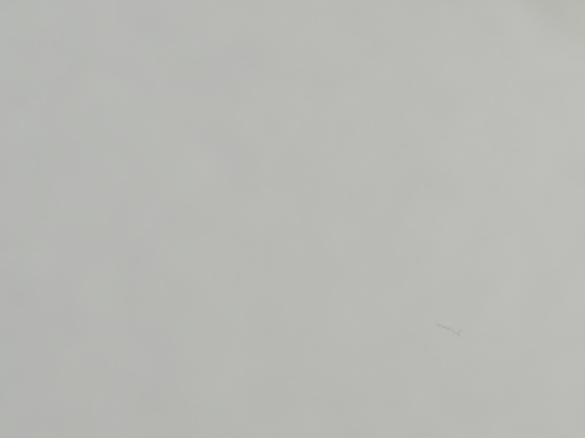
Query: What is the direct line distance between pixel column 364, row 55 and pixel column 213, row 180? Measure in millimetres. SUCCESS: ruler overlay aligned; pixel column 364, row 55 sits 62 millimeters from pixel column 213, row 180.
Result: 62 millimeters
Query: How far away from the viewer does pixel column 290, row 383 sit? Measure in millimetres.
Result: 297 millimeters
